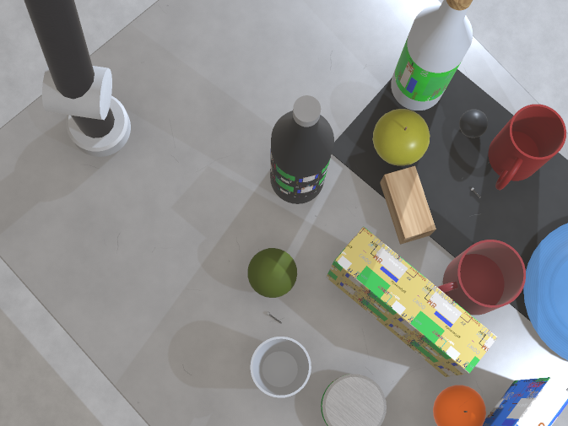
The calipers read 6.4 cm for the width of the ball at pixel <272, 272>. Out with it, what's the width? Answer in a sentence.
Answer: It's 6.4 cm, as stated.
